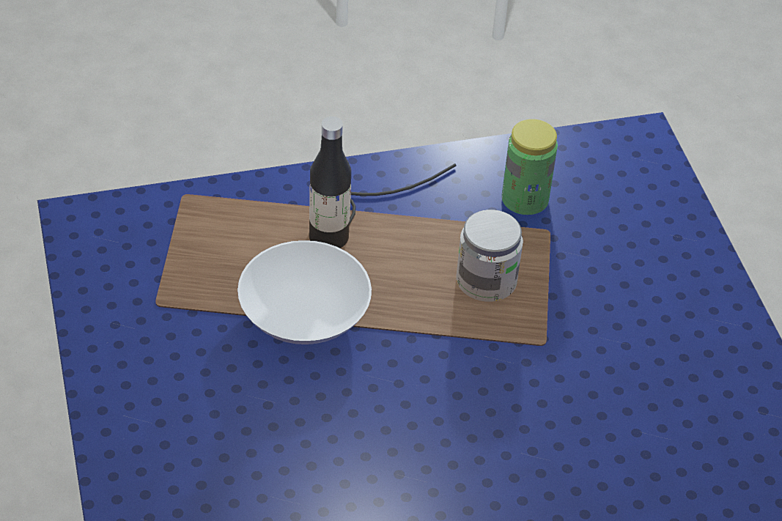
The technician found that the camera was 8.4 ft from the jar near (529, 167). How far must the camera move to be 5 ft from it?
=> 3.4 ft
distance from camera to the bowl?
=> 8.2 ft
